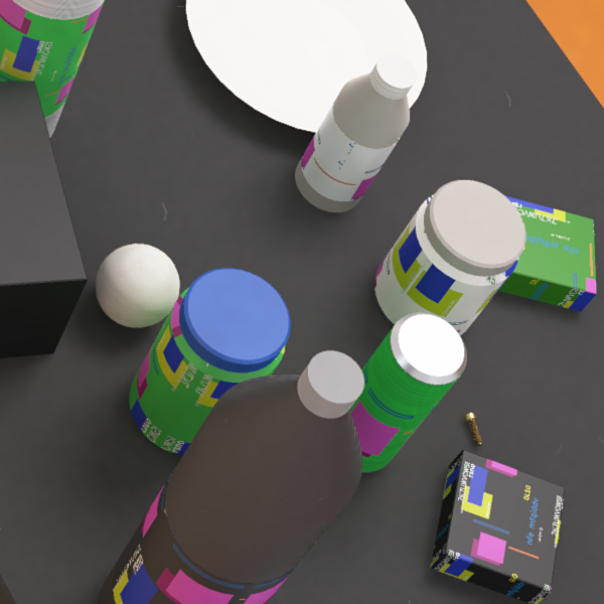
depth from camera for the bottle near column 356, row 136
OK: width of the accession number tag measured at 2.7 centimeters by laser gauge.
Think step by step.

True size ≈ 5.3 cm
Endpoints: (328, 112), (391, 151)
Apparent size = √((391 - 328)² + (151 - 112)²) = 74 px
Focal length ≈ 1850 px
Distance from the camera = focal length · true size / apparent size = 1850 · 5.3 / 74 = 132.5 cm
